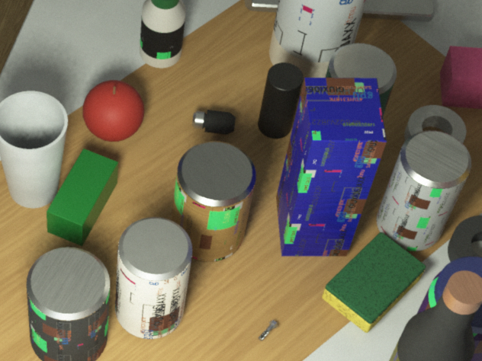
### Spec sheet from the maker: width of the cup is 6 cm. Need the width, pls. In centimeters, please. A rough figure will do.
6 cm.

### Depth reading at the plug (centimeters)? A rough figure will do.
126 cm.

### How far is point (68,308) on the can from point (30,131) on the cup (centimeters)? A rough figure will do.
22 cm.

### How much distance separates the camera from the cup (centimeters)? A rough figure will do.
121 cm.

